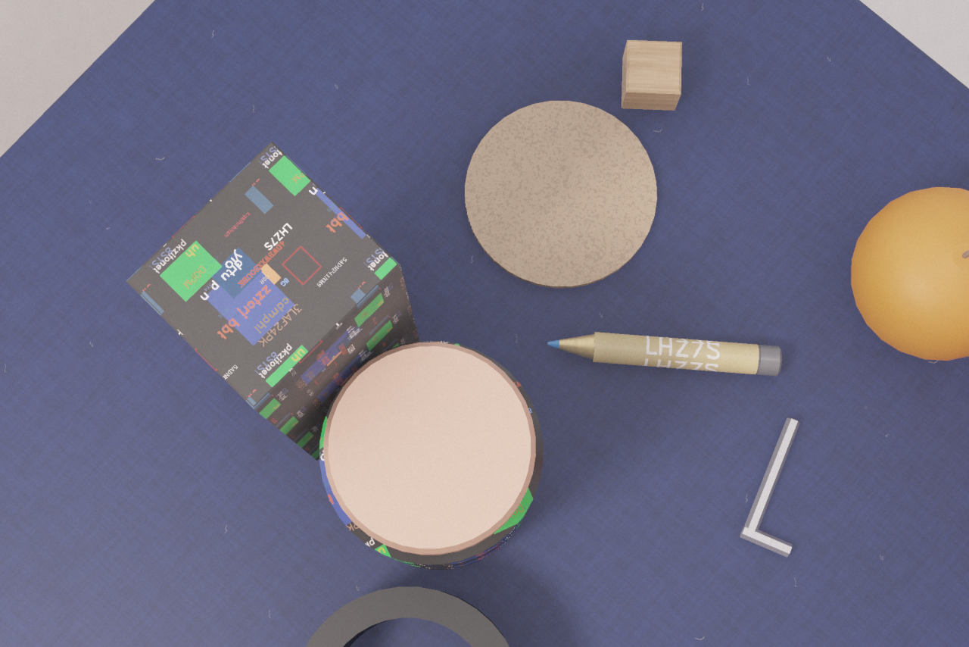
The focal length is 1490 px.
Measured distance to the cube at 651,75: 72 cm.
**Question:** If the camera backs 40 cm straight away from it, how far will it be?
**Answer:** 112 cm

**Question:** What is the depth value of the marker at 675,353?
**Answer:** 70.8 cm

